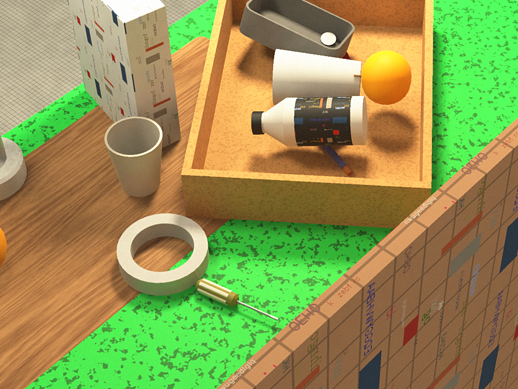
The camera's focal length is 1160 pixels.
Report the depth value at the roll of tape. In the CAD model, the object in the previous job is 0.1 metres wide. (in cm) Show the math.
Actual span ≈ 10.7 cm
Edges: (117, 261), (208, 248)
Span in pixels = √((208 - 117)² + (261 - 248)²) = 92 px
Distance = focal length × actual span / span in pixels = 1160 × 10.7 / 92 = 134.9 cm
